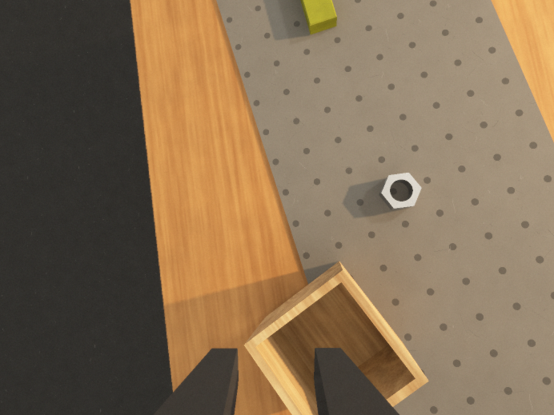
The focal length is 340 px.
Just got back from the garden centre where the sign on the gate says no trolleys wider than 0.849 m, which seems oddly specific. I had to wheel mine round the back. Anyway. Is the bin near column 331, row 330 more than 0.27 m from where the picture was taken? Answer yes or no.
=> Yes
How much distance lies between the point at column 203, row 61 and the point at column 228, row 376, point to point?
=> I get 0.373 m.
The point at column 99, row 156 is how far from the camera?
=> I'd estimate 1.351 m.
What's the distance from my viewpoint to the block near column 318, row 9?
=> Estimated at 0.347 m.
